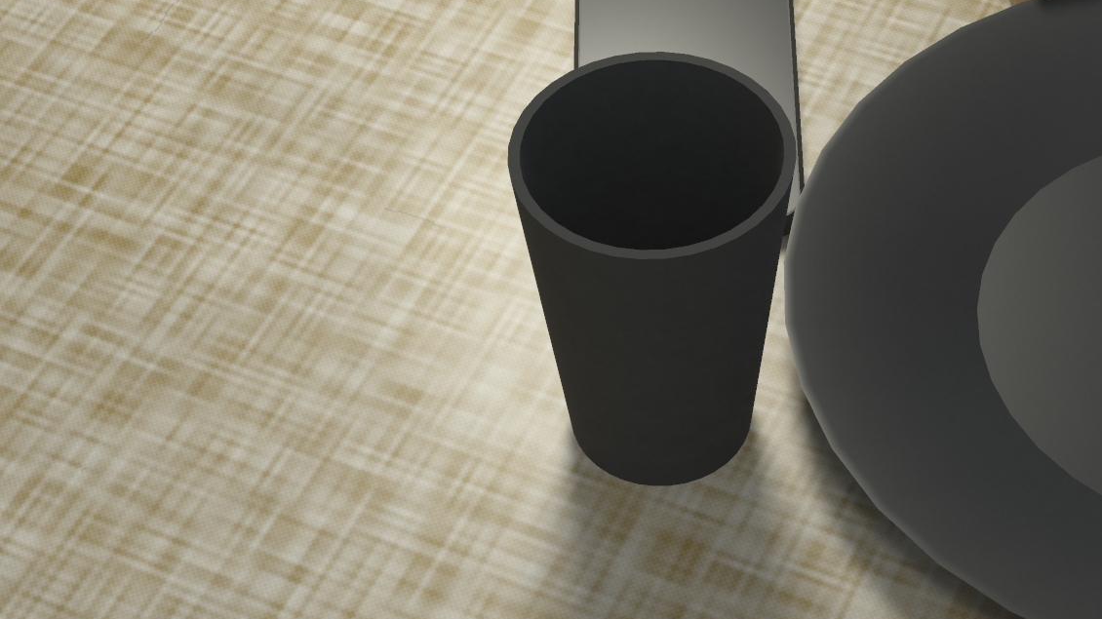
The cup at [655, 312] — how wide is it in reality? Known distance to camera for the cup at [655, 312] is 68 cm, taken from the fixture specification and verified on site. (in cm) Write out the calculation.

Distance ~ 68.0 cm (from the question)
Edges: (539, 296), (782, 236)
Span in the image = sqrt((782 - 539)**2 + (296 - 236)**2) = 250 px
Focal length ~ 2610 px
Physical span = distance * span in the image / focal length = 68.0 * 250 / 2610 = 6.5 cm
